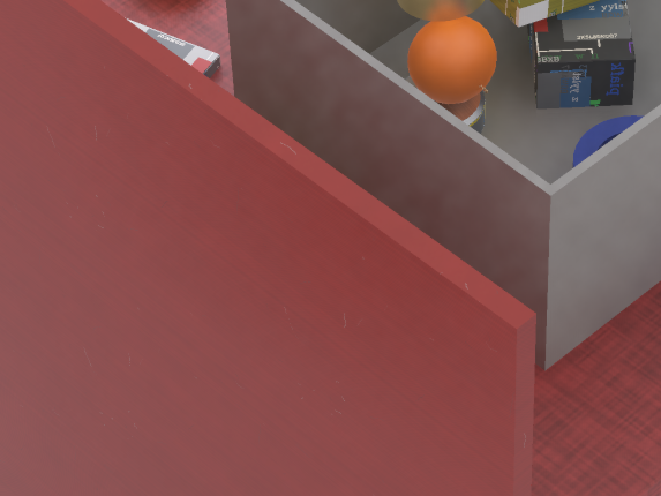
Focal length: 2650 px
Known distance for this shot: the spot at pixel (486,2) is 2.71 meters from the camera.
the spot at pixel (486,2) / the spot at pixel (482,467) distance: 0.76 meters
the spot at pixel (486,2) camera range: 2.71 meters
